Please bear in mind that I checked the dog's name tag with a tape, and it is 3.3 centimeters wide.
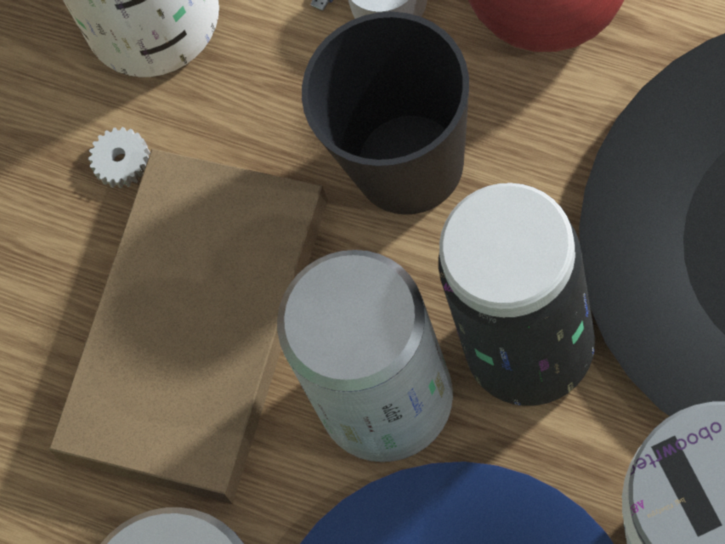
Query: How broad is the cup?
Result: 7.8 centimeters
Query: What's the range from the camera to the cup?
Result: 115.4 centimeters
